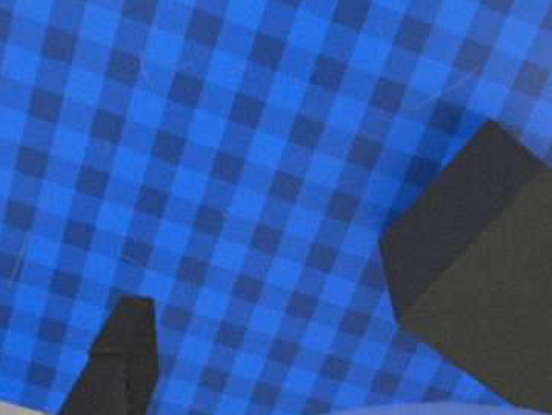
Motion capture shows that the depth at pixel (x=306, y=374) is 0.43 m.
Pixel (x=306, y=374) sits 0.43 m from the camera.
